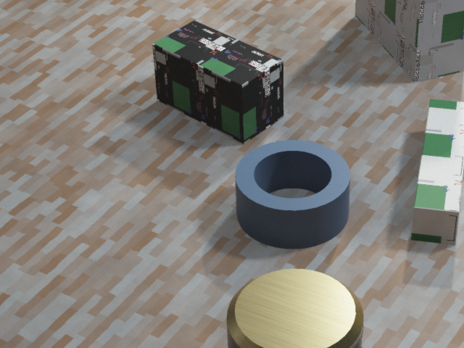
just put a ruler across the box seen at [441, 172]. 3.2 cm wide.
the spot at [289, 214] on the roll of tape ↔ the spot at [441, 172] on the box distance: 12.4 cm.
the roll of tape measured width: 8.3 cm.
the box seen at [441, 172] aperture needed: 3.2 cm.
